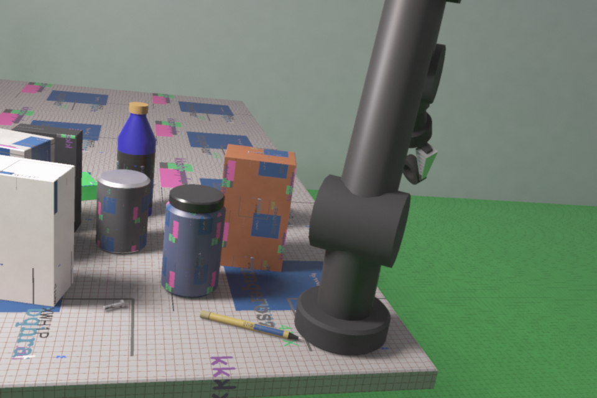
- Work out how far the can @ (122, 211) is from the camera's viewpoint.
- 85.3 centimetres.
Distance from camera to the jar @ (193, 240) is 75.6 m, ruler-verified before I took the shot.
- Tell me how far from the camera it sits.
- It looks closer to 75.6 centimetres, so I'd double-check that 75.6 m.
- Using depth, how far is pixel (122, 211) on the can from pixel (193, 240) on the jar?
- 15.6 centimetres.
